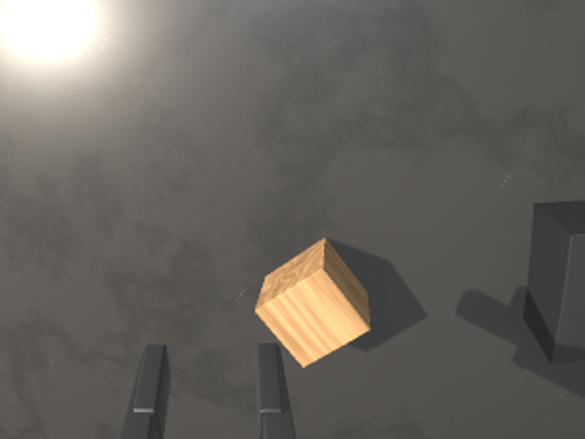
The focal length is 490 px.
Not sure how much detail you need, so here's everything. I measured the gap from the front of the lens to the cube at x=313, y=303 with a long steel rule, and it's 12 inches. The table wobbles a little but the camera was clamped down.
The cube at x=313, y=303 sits 12 inches from the camera.
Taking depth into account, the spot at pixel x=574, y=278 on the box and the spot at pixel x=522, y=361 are 4.9 inches apart.
